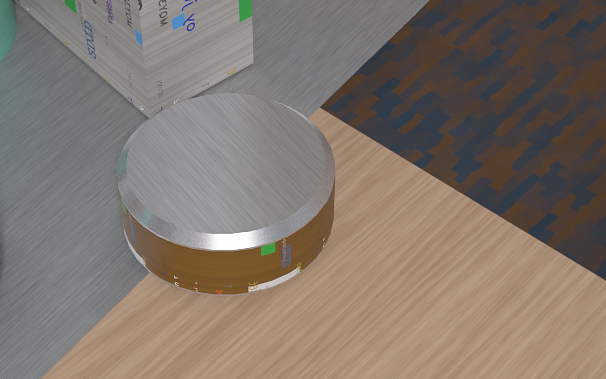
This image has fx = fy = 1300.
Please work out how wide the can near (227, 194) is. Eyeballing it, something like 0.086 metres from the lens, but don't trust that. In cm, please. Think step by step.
Depth ≈ 49.6 cm
Opposite edges: (119, 194), (334, 194)
Apparent size = 334 - 119 = 215 px
Actual size = depth * apparent size / focal length = 49.6 * 215 / 1300 = 8.2 cm
